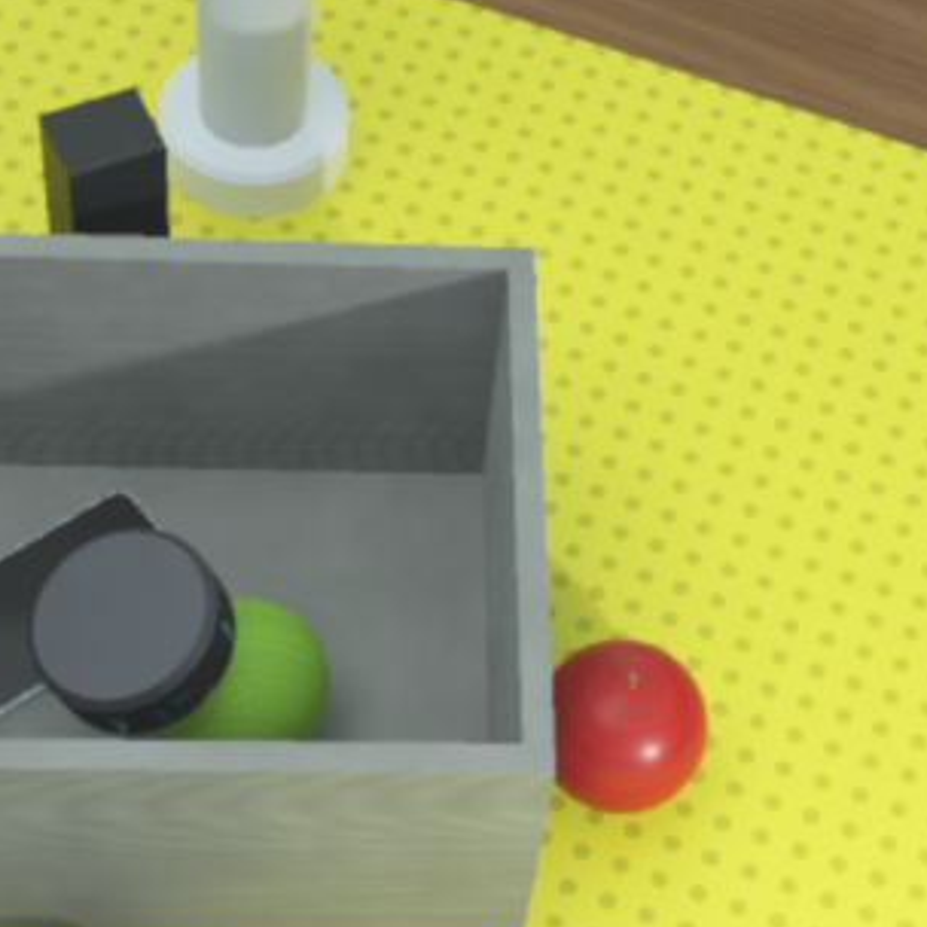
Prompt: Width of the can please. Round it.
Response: about 8cm

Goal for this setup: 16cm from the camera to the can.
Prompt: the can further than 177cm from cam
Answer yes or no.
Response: no

